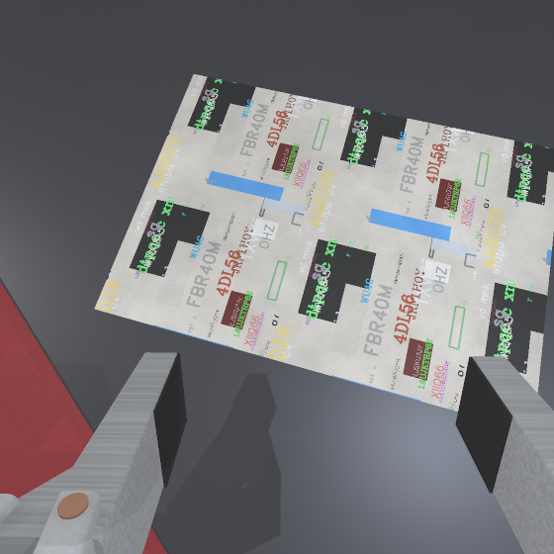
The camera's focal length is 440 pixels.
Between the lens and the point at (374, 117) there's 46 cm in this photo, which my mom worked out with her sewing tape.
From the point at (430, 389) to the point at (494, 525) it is 10.9 cm.
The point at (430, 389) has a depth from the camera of 37.2 cm.
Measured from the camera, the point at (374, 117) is 46 cm away.
